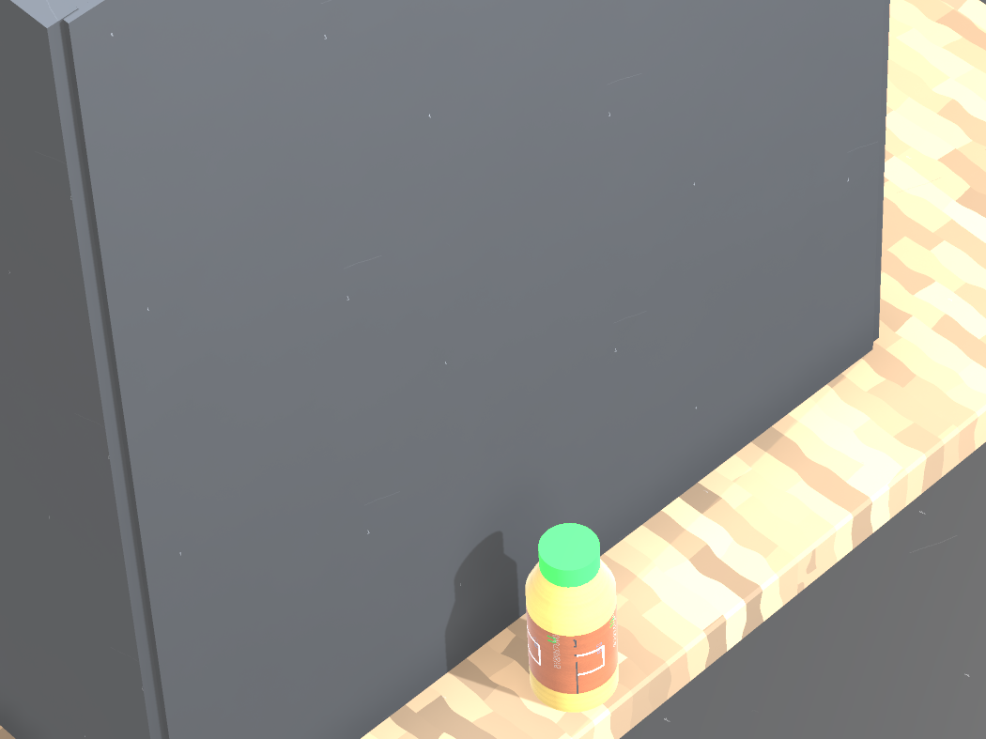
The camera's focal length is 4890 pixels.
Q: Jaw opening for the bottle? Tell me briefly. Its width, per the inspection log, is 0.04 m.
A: 0.04 m
